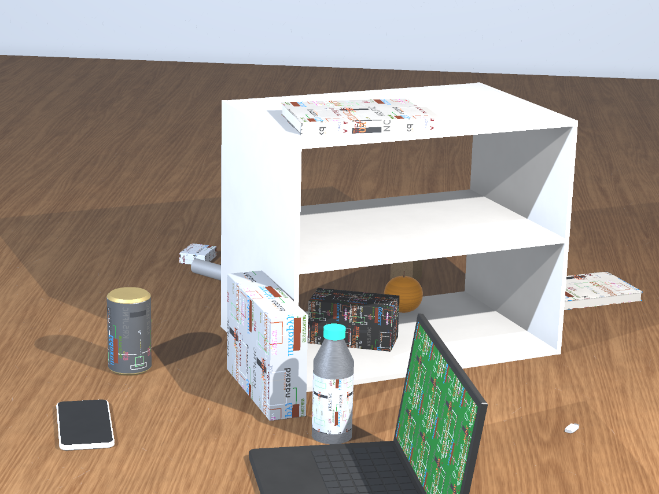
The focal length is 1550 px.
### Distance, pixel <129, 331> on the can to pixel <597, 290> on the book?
0.87 m

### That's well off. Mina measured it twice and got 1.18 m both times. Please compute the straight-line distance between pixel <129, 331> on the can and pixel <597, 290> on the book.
1.18 m

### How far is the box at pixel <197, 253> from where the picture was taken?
3.88 m

